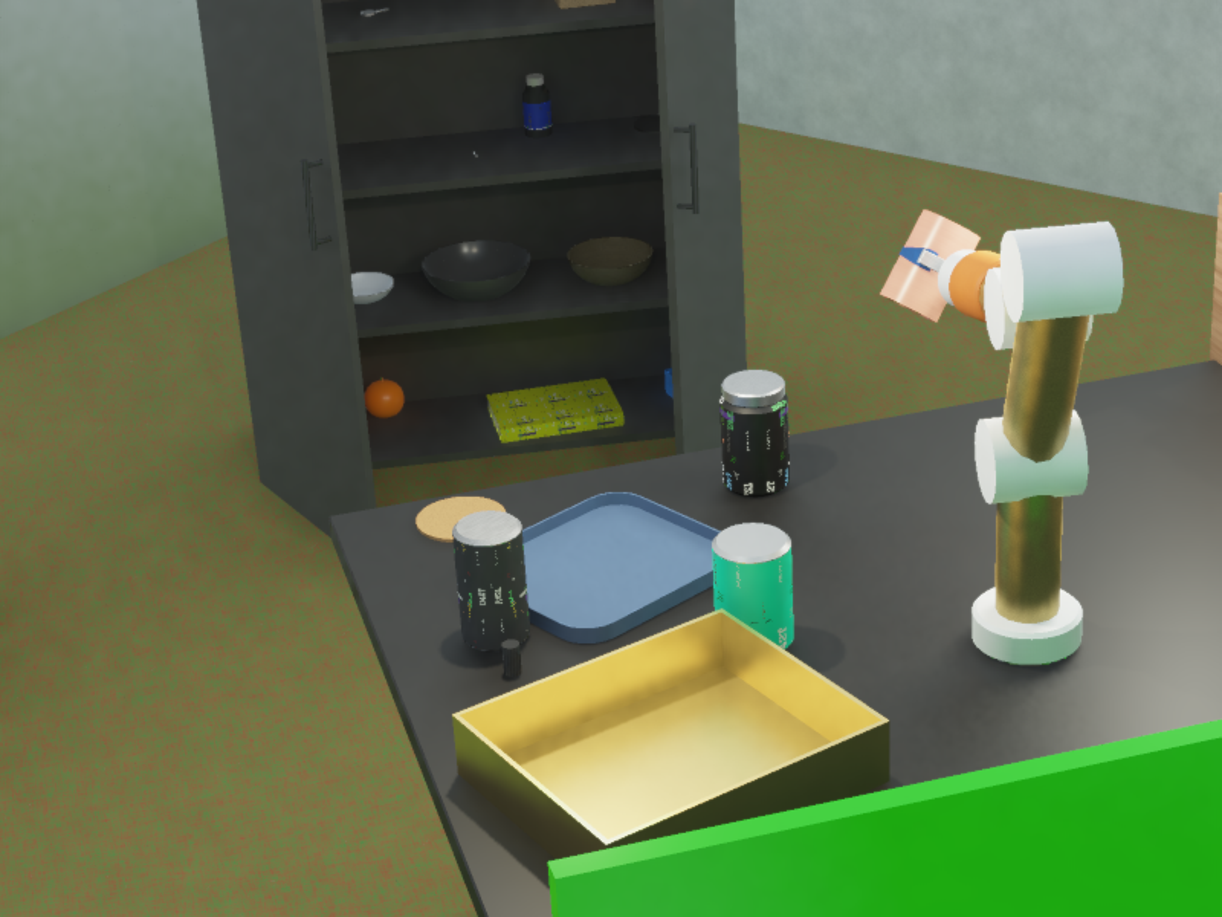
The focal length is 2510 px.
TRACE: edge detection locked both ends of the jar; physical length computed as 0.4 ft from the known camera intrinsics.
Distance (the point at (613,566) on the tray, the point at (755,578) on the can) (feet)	0.8
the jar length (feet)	0.4
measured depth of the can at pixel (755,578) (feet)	7
